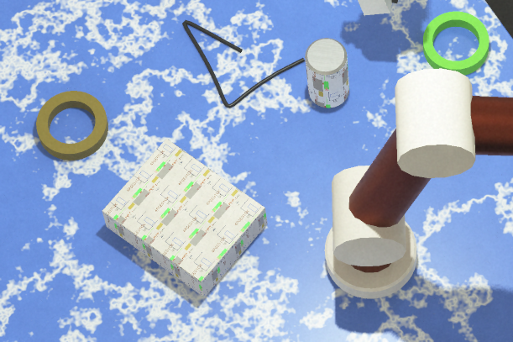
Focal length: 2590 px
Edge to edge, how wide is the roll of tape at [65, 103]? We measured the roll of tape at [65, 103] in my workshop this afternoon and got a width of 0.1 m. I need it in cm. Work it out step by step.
True size ~ 10.0 cm (your figure)
There's nothing to calculate: the width is 10.0 cm.
